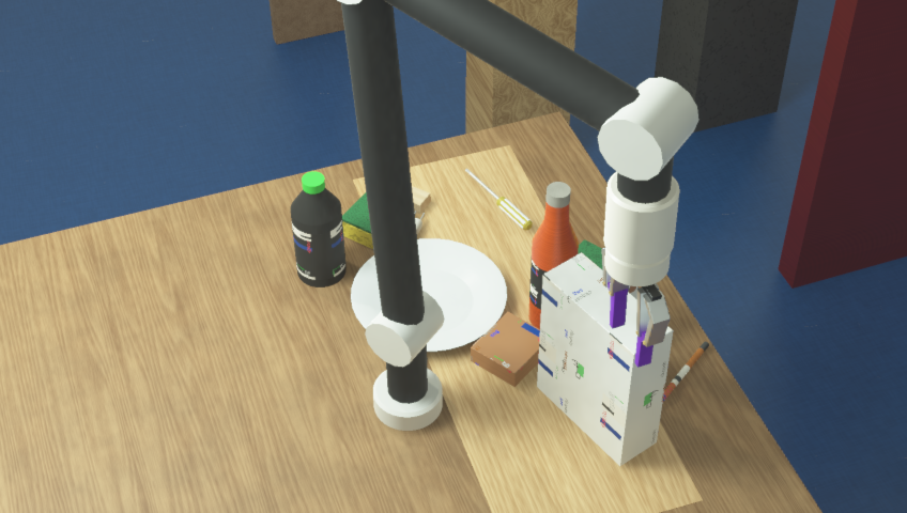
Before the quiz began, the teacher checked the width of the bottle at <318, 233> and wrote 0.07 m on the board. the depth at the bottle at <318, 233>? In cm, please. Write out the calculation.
True size ~ 7.0 cm (from the question)
Edges: (293, 231), (342, 226)
Size in the image = sqrt((342 - 293)**2 + (231 - 226)**2) = 49 px
Focal length ~ 1480 px
Distance from the camera = focal length * true size / size in the image = 1480 * 7.0 / 49 = 211.4 cm
